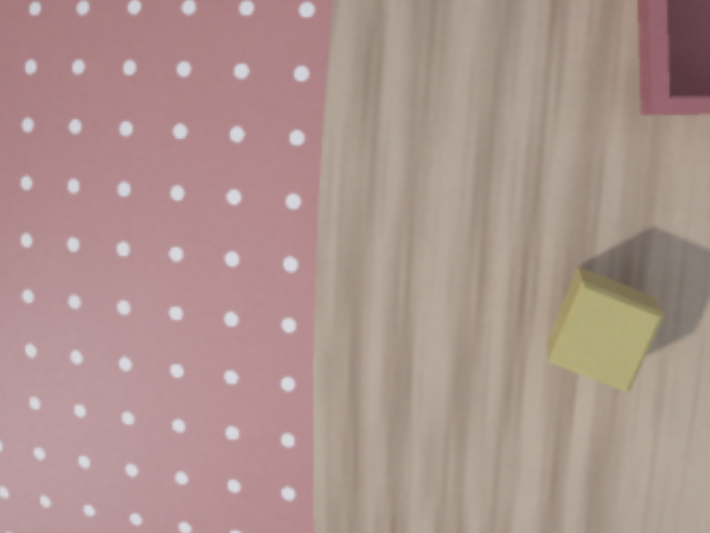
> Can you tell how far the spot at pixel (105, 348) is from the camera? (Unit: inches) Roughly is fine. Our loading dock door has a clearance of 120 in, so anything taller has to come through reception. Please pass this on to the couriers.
12 in
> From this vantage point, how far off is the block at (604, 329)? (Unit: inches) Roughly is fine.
9 in
